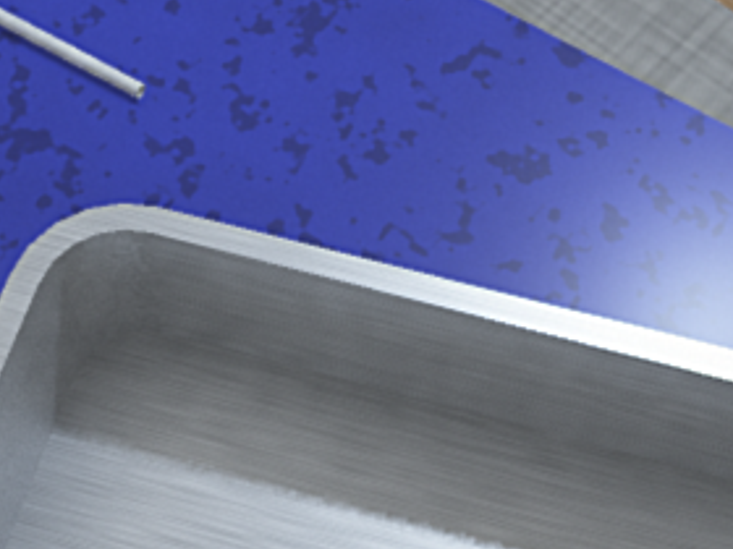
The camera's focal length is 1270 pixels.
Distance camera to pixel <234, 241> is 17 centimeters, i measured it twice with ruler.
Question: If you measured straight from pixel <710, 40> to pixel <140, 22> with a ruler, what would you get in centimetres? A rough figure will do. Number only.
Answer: 10

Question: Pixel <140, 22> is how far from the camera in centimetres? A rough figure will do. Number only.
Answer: 23

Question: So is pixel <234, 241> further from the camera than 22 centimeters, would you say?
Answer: no

